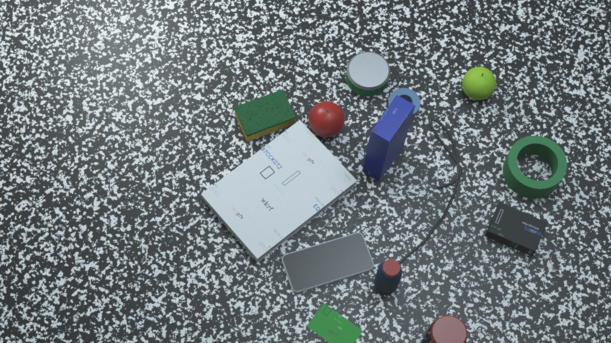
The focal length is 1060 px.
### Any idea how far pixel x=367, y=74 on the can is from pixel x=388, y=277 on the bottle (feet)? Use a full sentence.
Taking depth into account, pixel x=367, y=74 on the can and pixel x=388, y=277 on the bottle are 1.4 feet apart.

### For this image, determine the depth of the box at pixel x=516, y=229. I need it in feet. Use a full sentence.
The box at pixel x=516, y=229 is at a depth of 6.3 feet.

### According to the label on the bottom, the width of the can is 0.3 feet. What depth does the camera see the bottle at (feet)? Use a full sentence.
The z-distance from the camera to the bottle is 6.5 feet.

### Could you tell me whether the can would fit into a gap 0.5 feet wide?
Yes

